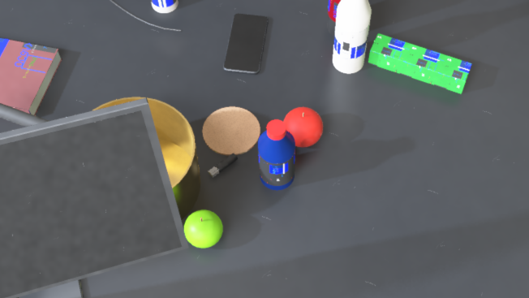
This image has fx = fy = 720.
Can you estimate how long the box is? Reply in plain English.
The span of the box along its longest direction is 185 mm.

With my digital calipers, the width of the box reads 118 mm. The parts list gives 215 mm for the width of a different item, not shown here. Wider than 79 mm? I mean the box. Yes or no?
Yes

